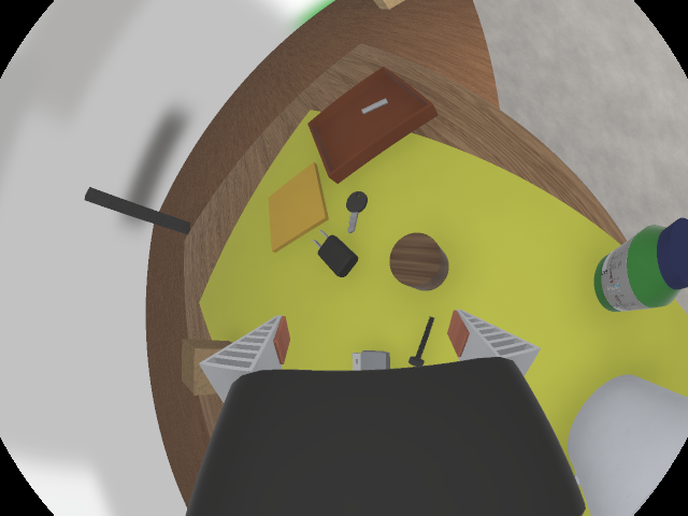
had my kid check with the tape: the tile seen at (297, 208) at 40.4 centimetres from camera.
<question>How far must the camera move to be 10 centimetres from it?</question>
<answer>30.4 centimetres</answer>
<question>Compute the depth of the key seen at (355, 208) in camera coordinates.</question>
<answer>33.6 centimetres</answer>
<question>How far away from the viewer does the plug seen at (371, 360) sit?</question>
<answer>26.1 centimetres</answer>
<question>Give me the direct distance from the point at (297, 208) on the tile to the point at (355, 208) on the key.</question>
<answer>11.9 centimetres</answer>
